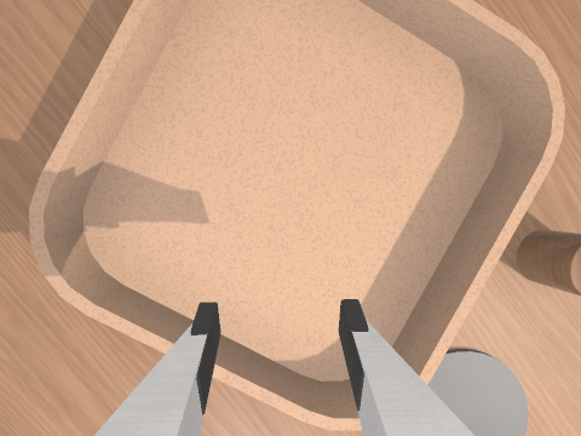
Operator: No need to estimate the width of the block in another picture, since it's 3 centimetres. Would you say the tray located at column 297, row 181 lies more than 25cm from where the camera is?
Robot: no
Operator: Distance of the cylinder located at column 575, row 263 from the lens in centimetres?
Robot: The cylinder located at column 575, row 263 has a depth from the camera of 19.6cm.
